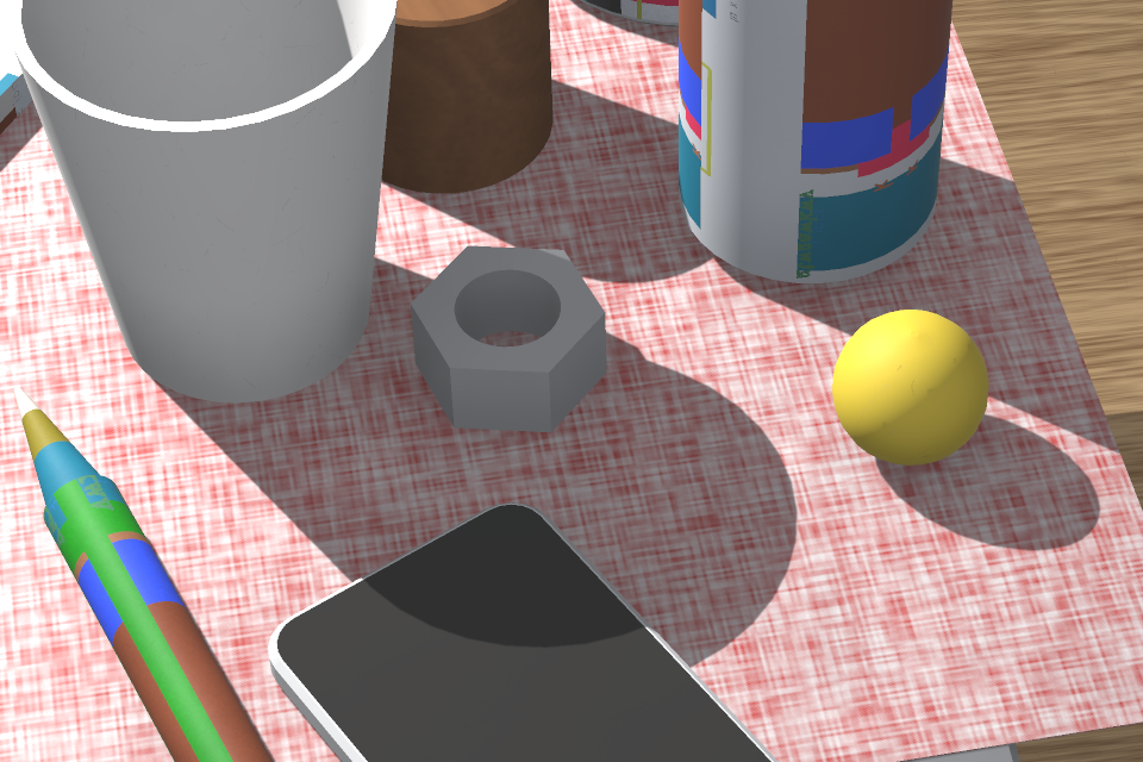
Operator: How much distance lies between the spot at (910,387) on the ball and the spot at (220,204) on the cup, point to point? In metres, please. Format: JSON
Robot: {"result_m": 0.154}
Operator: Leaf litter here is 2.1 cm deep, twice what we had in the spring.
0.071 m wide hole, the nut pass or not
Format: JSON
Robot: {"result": true}
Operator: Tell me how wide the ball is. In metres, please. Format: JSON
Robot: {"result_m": 0.034}
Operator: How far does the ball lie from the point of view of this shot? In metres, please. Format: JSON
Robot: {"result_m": 0.725}
